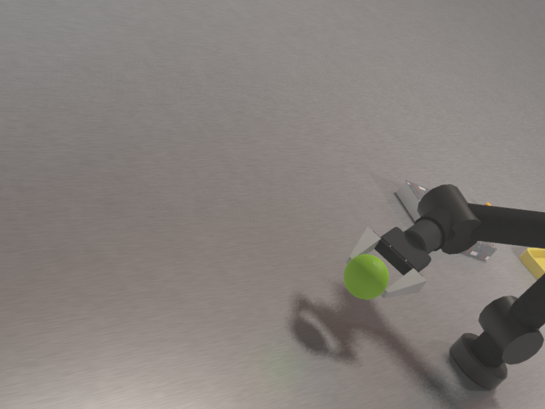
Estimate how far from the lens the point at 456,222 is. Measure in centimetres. Approximately 258 centimetres.
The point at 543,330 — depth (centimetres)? Approximately 312 centimetres.
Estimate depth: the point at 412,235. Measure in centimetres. Approximately 253 centimetres.
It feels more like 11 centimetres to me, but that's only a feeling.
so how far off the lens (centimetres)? Approximately 253 centimetres.
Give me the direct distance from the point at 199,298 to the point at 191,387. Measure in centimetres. Approximately 22 centimetres.
